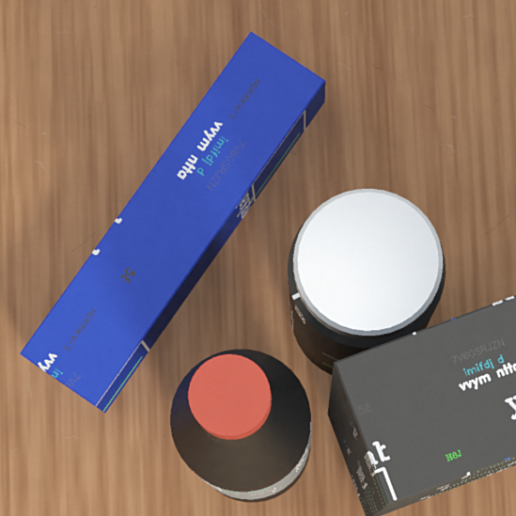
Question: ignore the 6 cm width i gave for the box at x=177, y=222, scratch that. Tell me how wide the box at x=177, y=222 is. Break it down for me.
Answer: Distance ≈ 78.5 cm
Opposite edges: (136, 192), (219, 250)
Size in the image = √((219 − 136)² + (250 − 192)²) = 101 px
Focal length ≈ 1560 px
Physical size = distance × size in the image / focal length = 78.5 × 101 / 1560 = 5.1 cm
